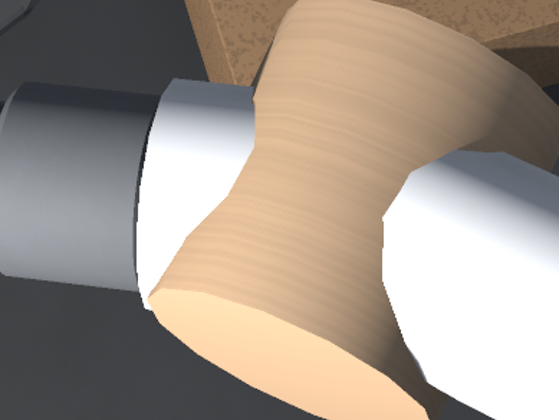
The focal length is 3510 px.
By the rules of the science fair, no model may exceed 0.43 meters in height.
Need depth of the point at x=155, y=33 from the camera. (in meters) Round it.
About 1.67 meters
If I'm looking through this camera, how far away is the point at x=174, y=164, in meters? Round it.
About 1.2 meters
